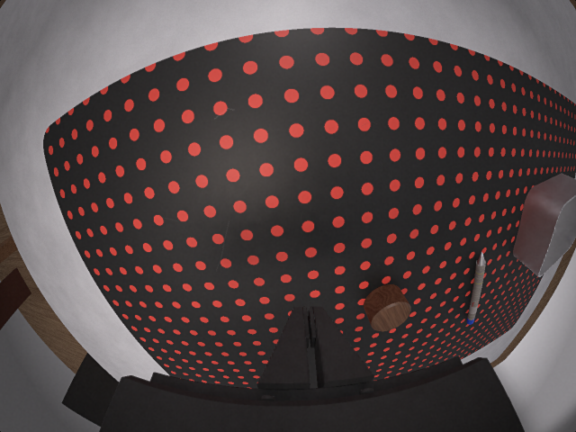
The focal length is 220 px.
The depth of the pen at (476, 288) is 0.162 m.
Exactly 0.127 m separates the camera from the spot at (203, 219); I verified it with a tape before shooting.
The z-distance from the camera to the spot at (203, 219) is 0.127 m.
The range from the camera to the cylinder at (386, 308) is 0.136 m.
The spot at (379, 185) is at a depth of 0.123 m.
